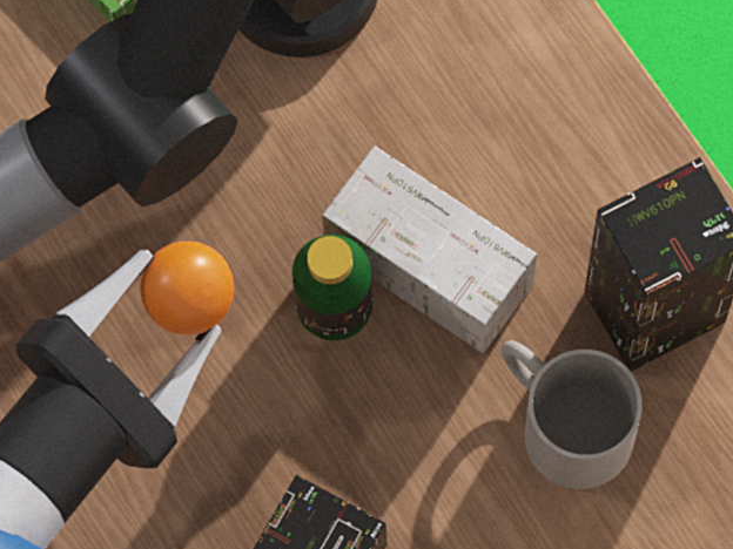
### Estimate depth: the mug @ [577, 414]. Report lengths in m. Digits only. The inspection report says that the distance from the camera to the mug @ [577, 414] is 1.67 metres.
1.67

